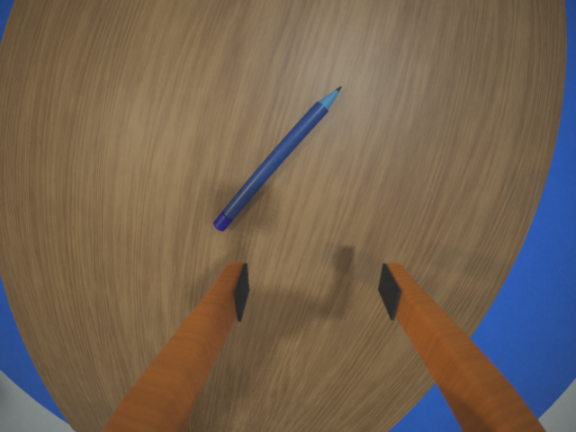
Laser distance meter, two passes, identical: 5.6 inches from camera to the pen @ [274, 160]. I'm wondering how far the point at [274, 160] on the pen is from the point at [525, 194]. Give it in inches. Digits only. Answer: 7.4
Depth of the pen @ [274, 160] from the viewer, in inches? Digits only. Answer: 5.6
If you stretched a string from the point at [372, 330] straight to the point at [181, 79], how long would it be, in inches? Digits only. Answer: 8.5
